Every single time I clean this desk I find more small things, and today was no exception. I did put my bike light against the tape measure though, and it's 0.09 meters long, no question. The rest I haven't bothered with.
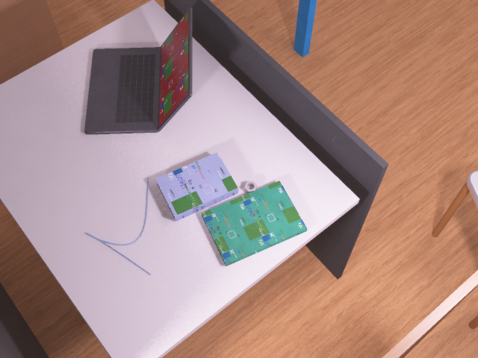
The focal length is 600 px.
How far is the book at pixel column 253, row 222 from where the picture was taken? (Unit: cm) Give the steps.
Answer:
Physical size ≈ 24.2 cm
Edges: (213, 239), (293, 205)
Apparent size = sqrt((293 - 213)^2 + (239 - 205)^2) = 87 px
Distance = focal length * physical size / apparent size = 600 * 24.2 / 87 = 166.9 cm
